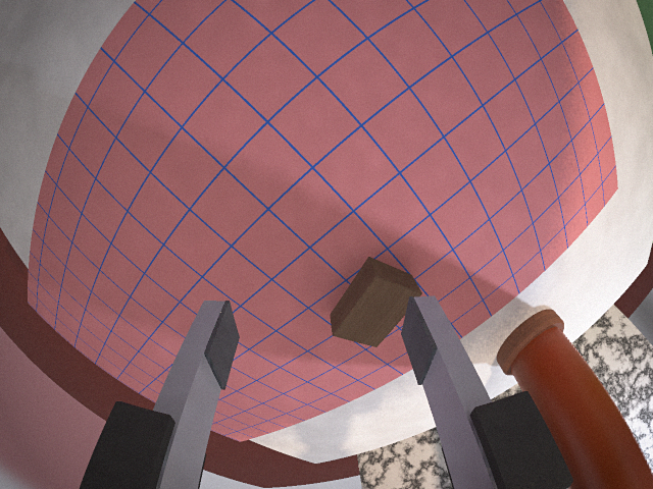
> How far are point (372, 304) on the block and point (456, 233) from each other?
71 mm
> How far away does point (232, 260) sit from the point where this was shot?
156 mm
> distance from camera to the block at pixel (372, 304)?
151 mm
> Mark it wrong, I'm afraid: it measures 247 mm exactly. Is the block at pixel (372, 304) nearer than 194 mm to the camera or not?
no
